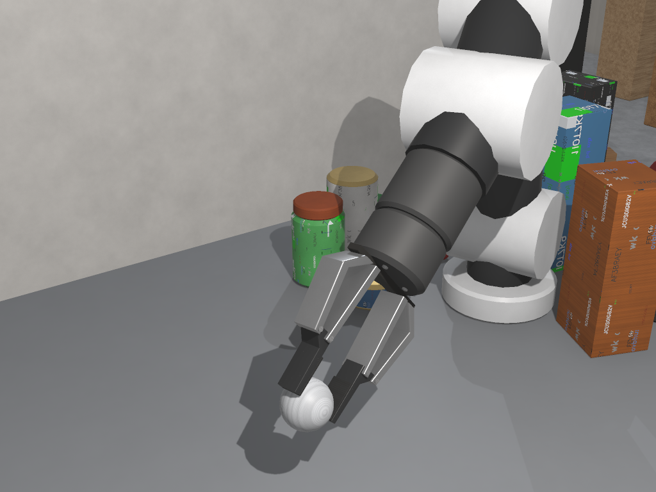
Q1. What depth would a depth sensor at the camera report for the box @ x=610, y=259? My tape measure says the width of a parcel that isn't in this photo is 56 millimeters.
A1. 811 millimeters

